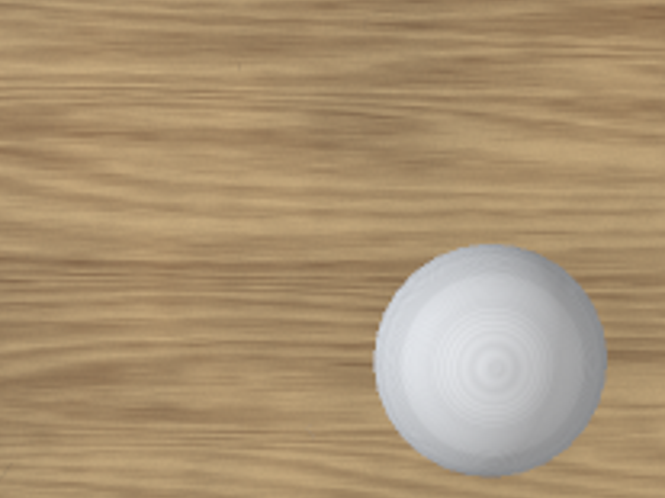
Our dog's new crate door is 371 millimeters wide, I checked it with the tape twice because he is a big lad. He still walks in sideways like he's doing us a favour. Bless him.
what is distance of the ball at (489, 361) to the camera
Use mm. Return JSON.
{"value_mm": 268}
